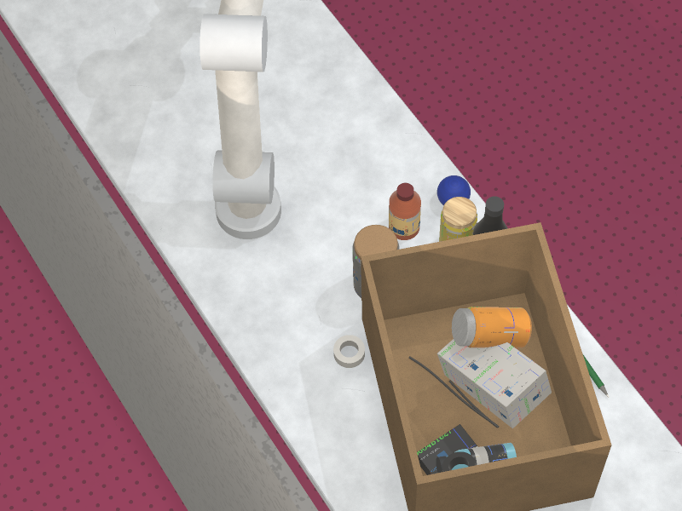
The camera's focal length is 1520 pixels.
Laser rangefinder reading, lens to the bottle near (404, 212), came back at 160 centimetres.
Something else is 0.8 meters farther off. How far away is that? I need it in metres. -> 2.4 meters
